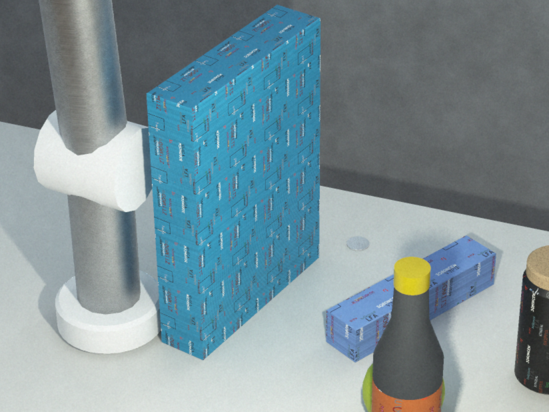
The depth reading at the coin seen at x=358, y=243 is 1.81 m.
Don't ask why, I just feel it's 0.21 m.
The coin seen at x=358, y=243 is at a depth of 1.81 m.
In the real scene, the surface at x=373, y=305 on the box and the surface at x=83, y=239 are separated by 0.29 m, point to point.
